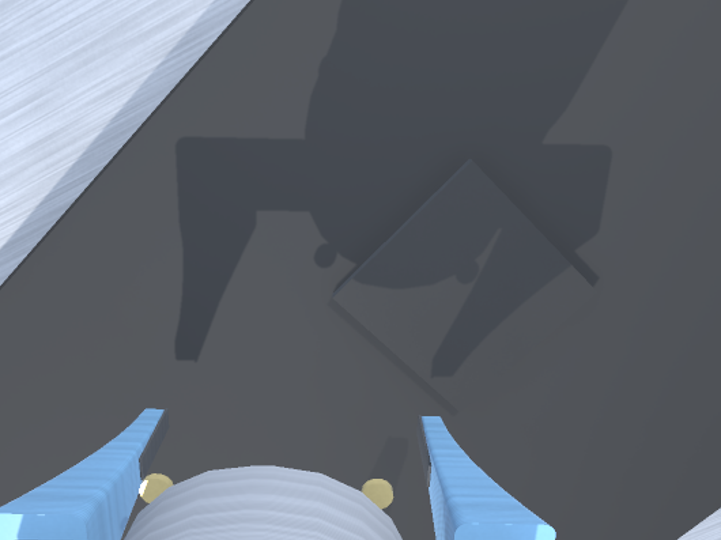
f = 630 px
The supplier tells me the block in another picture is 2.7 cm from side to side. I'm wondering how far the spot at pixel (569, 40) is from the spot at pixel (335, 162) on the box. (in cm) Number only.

5.9

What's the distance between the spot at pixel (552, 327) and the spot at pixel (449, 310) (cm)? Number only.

2.7

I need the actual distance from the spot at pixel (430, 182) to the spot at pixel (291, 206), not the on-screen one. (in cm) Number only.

3.4

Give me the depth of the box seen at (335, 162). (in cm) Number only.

14.8

